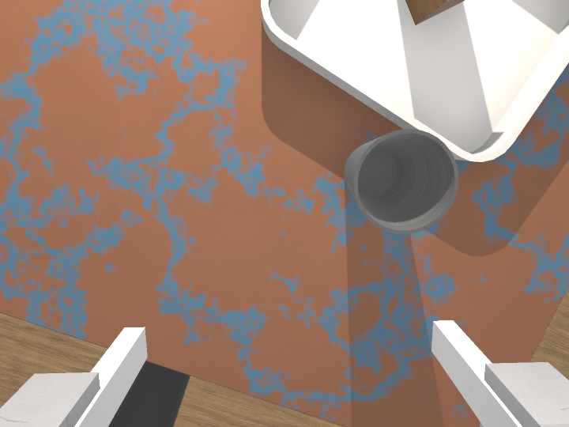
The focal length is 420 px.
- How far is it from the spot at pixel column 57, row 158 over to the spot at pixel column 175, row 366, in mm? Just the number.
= 249
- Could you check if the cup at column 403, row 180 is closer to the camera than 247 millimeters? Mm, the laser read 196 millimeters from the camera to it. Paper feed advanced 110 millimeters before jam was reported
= yes
